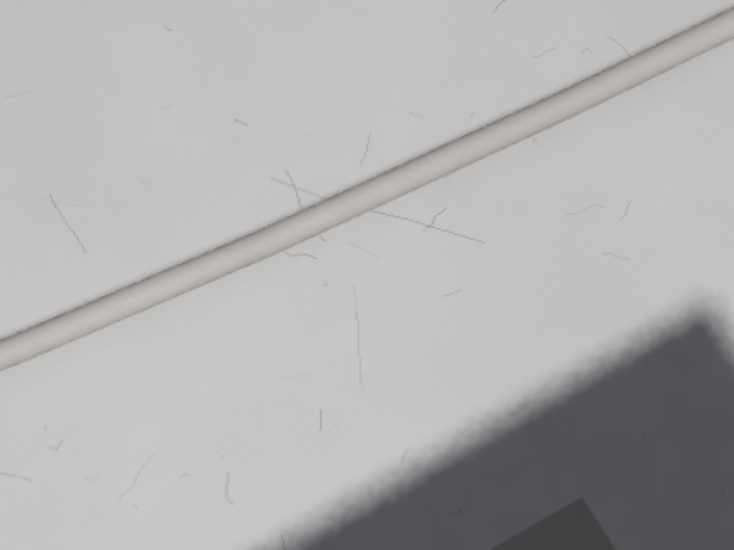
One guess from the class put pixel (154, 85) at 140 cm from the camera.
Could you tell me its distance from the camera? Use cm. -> Around 144 cm
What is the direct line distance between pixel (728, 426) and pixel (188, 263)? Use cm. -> Around 10 cm
